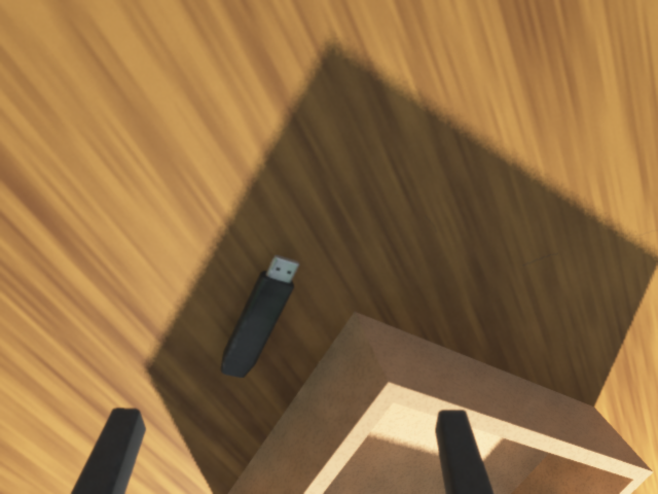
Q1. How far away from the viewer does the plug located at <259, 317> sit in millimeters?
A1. 164 millimetres

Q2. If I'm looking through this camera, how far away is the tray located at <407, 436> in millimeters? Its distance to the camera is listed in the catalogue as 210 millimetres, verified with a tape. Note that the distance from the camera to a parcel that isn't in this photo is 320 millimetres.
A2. 210 millimetres

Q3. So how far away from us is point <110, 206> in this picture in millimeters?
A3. 142 millimetres

